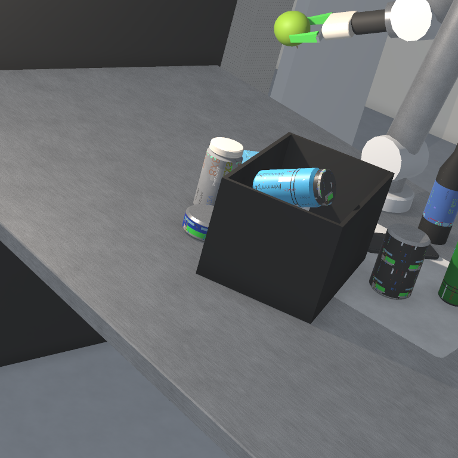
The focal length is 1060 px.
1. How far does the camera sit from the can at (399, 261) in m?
1.74m
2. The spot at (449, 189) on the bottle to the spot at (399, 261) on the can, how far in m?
0.3m
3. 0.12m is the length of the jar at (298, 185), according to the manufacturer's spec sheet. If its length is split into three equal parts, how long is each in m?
0.04m
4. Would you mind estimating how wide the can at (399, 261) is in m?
0.07m
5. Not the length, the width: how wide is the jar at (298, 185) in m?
0.06m
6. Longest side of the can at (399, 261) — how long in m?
0.12m
